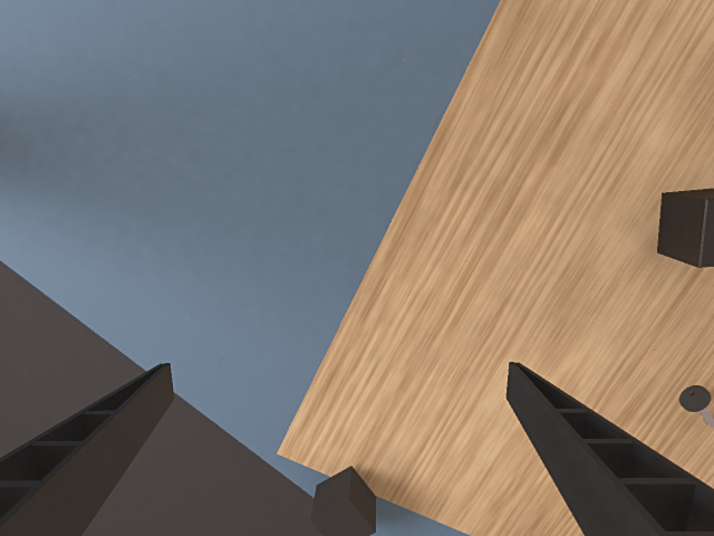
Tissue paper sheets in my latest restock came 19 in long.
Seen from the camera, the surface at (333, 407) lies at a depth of 14.5 in.
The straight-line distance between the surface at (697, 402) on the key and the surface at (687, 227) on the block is 6.3 in.
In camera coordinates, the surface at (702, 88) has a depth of 11.5 in.
